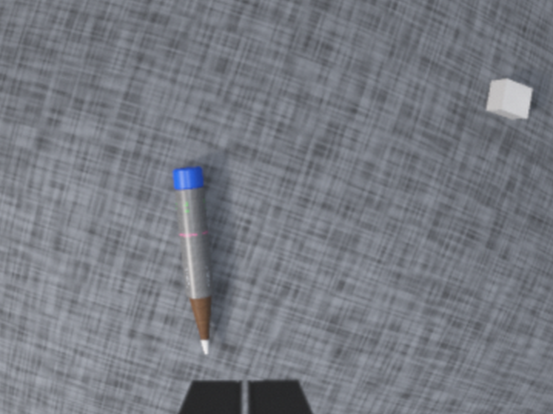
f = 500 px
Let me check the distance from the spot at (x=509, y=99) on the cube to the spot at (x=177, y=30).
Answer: roughly 22.1cm
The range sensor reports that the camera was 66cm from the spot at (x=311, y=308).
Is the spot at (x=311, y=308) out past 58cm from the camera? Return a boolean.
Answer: true
